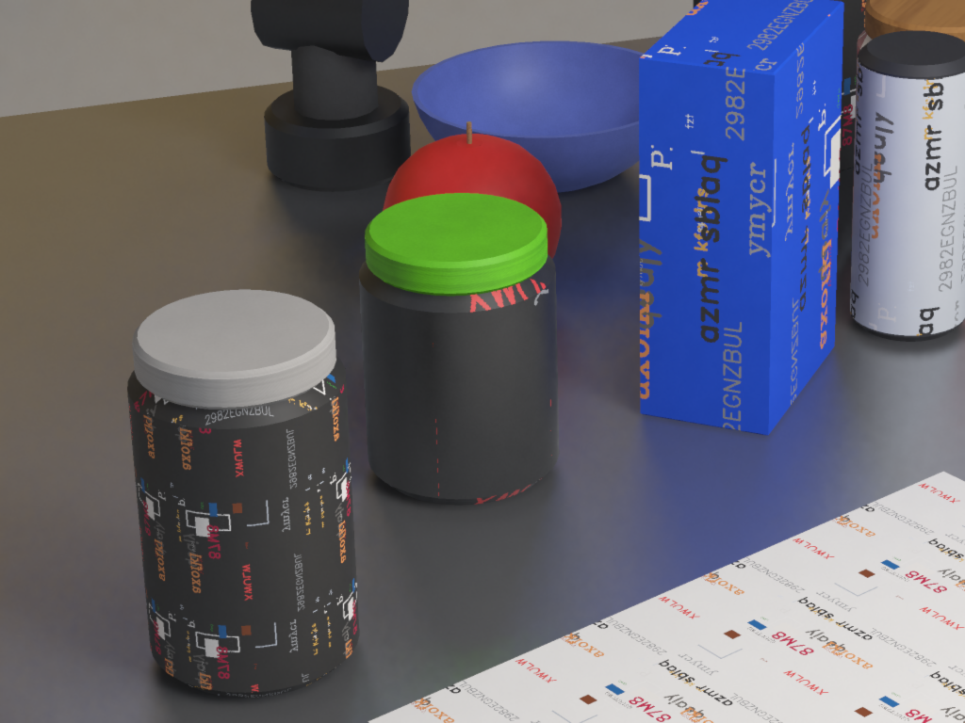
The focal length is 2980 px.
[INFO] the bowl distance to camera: 1597 mm
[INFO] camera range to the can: 1324 mm
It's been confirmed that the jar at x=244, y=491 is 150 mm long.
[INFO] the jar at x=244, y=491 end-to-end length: 150 mm
